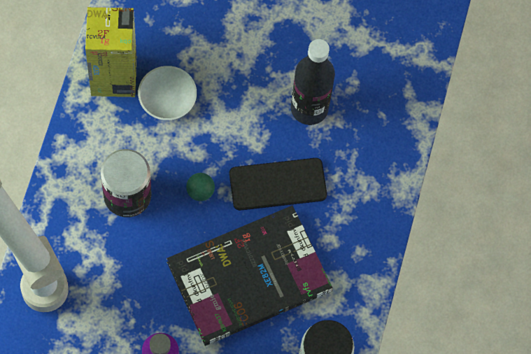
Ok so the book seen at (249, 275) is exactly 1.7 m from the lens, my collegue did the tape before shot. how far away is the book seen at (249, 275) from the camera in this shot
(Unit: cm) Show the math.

Distance = 170.0 cm (your figure)
Answer: 170.0 cm
